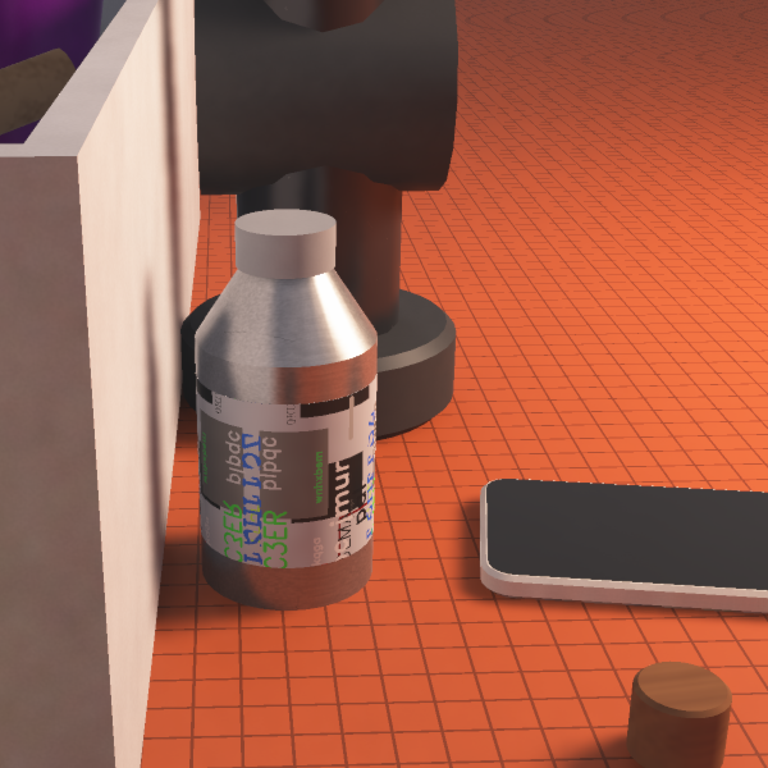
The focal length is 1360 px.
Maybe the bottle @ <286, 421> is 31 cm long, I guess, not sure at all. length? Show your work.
Distance from the camera ≈ 41.4 cm
Endpoints: (286, 209), (286, 609)
Size in the image = 609 − 209 = 400 px
Physical size = distance from the camera × size in the image / focal length = 41.4 × 400 / 1360 = 12.2 cm
